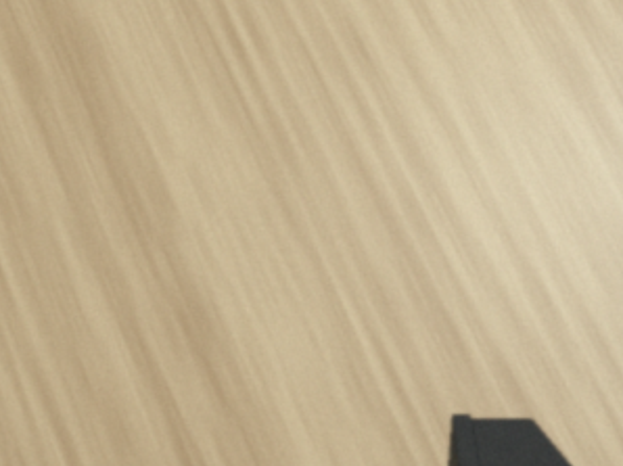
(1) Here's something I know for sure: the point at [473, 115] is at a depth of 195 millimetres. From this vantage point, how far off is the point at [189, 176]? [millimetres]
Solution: 195 millimetres
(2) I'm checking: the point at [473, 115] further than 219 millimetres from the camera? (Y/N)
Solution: N
